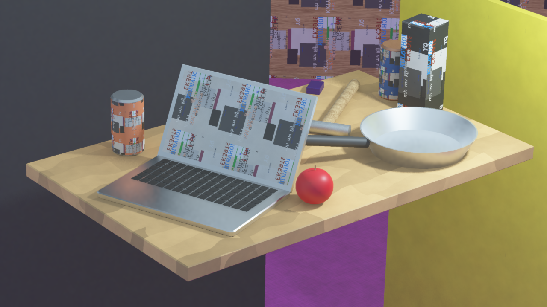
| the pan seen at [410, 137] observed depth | 3.26 metres |
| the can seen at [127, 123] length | 0.13 metres |
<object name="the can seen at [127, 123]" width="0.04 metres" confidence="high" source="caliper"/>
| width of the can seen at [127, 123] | 0.04 metres |
